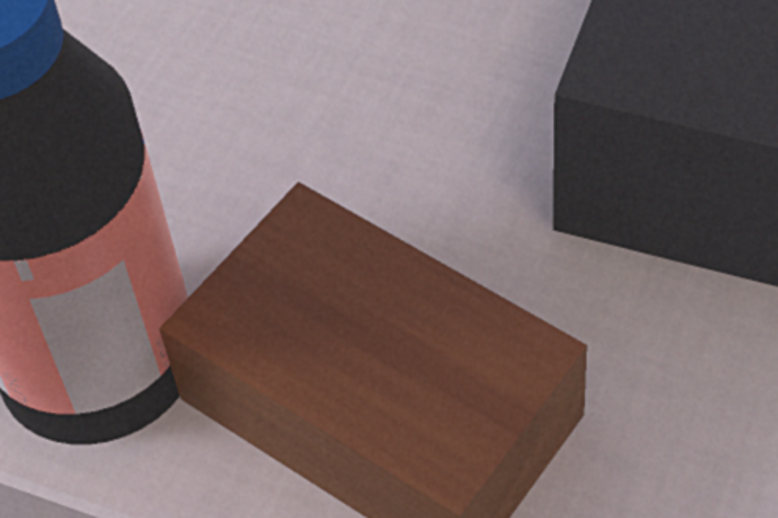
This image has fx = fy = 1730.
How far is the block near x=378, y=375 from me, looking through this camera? 15.2 inches
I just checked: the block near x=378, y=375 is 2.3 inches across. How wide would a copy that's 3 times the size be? 6.9 inches
